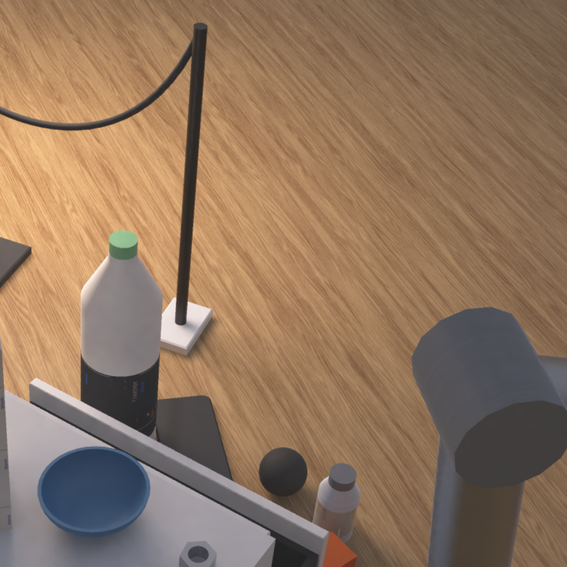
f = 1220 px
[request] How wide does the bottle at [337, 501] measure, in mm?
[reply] 46
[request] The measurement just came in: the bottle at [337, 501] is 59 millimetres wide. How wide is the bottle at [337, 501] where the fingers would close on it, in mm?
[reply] 59
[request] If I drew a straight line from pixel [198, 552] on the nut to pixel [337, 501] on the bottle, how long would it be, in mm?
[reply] 495
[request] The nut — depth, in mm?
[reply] 1262
